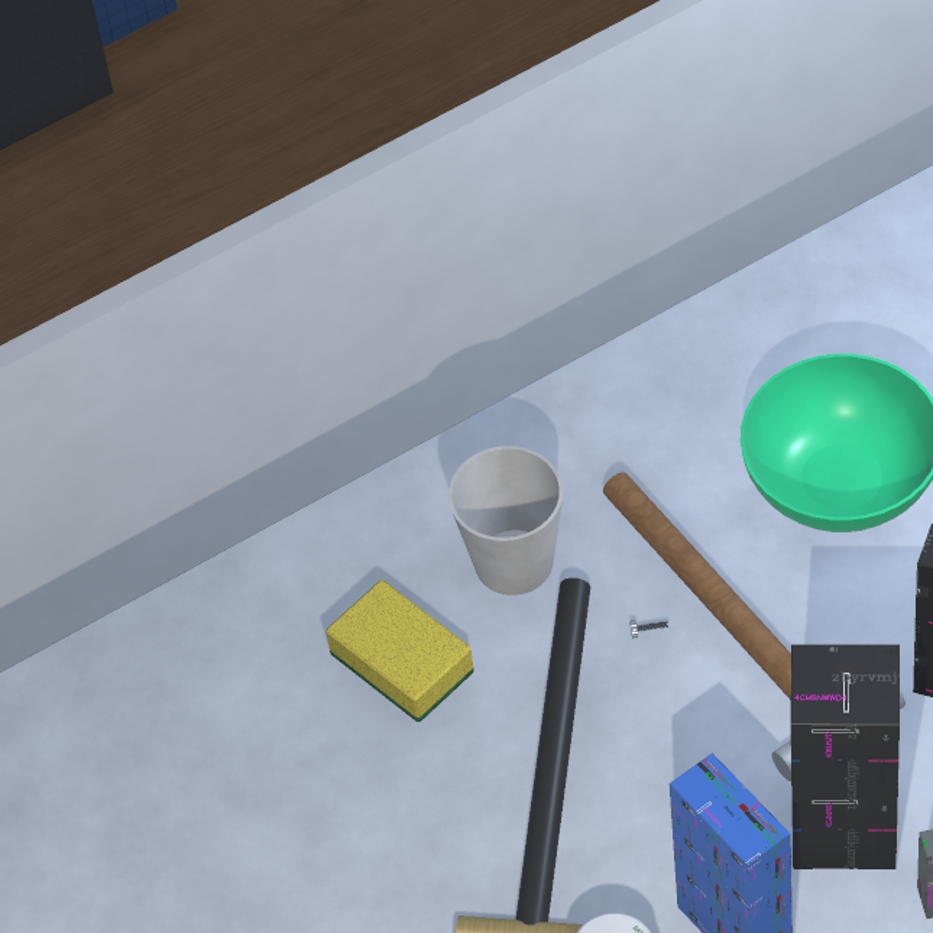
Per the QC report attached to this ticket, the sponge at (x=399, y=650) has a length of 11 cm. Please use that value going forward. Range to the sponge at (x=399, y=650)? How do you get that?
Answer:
Real size ≈ 11.0 cm (as stated)
Endpoints: (347, 609), (452, 691)
Size in pixels = √((452 - 347)² + (691 - 609)²) = 133 px
Focal length ≈ 4130 px
Depth = focal length · real size / size in pixels = 4130 · 11.0 / 133 = 341.6 cm
